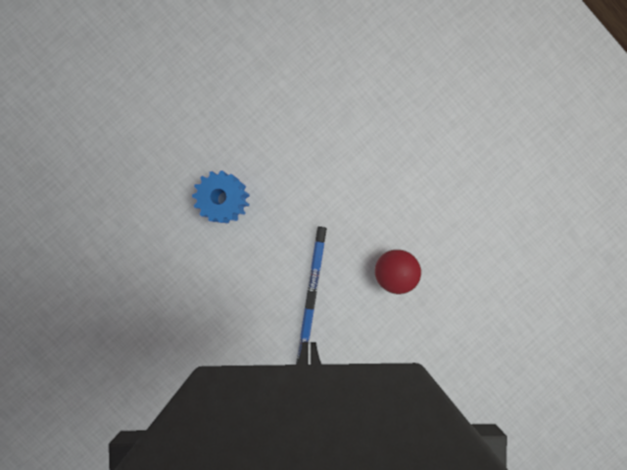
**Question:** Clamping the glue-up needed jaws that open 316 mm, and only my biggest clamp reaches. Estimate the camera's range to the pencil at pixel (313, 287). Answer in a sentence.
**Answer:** The depth of the pencil at pixel (313, 287) is 247 mm.

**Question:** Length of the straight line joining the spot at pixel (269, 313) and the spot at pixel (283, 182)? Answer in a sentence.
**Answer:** A string stretched from the spot at pixel (269, 313) to the spot at pixel (283, 182) would measure 113 mm.

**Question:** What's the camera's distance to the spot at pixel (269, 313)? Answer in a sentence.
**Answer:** Along the camera's viewing axis, the spot at pixel (269, 313) is 255 mm out.

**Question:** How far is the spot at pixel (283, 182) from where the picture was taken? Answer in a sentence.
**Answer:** The depth at the spot at pixel (283, 182) is 253 mm.

